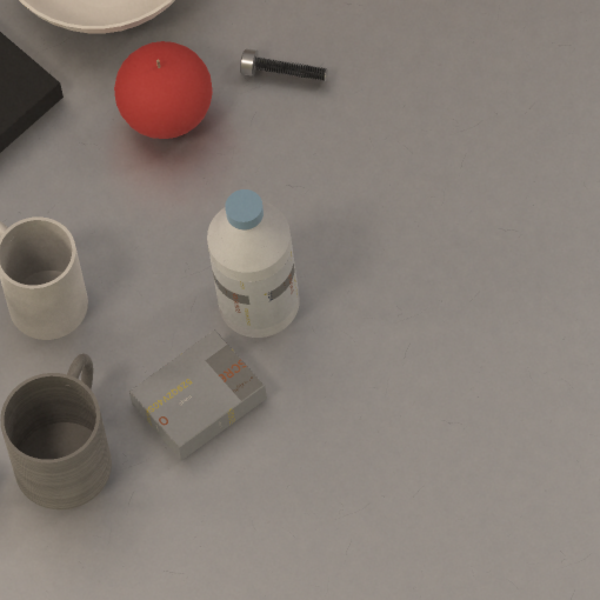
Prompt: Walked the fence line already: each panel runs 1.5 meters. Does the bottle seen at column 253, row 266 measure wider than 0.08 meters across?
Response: No

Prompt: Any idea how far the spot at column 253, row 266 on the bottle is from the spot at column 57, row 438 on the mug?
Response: 0.23 meters

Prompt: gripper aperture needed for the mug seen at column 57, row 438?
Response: 0.08 meters

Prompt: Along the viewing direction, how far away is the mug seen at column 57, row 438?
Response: 3.53 meters

